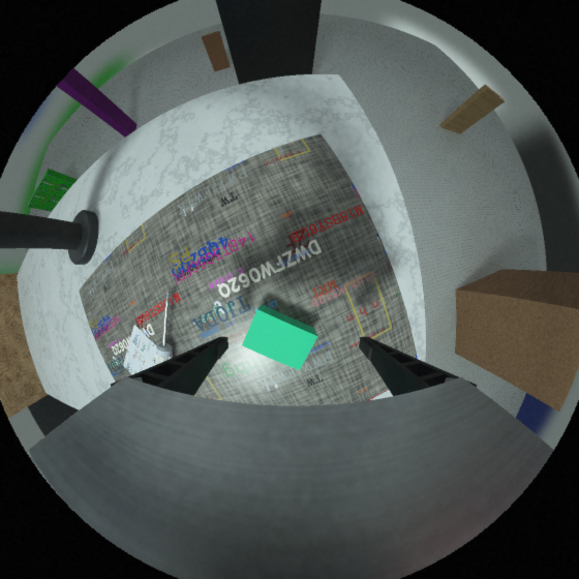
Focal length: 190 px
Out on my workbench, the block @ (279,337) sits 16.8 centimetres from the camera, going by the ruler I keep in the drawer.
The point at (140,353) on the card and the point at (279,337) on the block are 20.1 centimetres apart.
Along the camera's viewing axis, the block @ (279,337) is 16.8 centimetres out.
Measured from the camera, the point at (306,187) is 18.2 centimetres away.
